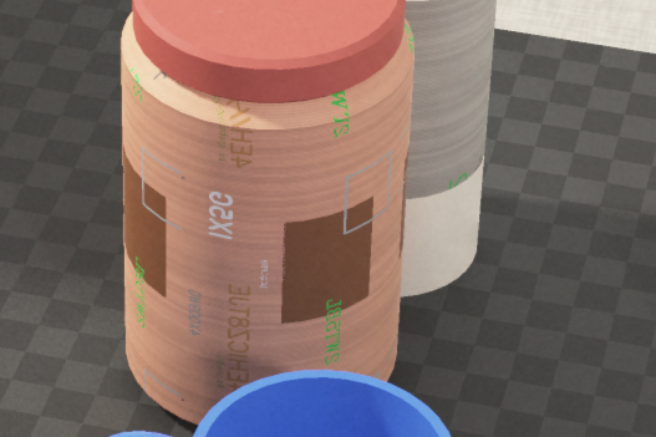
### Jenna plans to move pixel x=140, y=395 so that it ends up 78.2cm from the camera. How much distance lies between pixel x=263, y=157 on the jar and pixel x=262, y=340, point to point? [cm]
around 6.7cm

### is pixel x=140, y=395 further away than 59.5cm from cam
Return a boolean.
true

